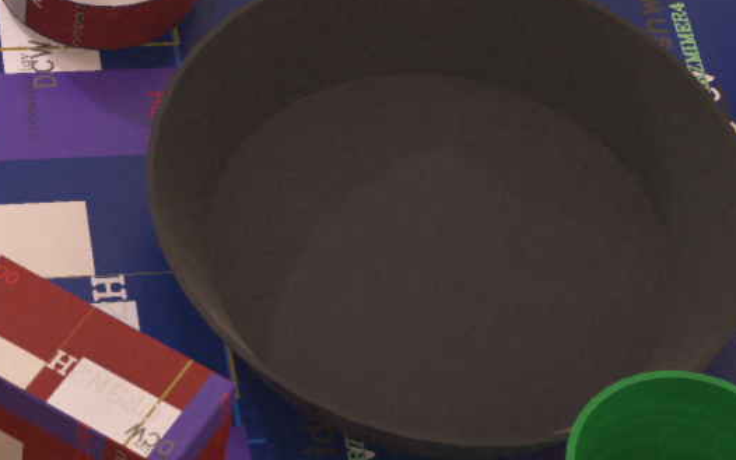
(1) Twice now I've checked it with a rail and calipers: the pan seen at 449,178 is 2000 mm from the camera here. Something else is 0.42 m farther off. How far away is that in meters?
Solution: 2.42 m
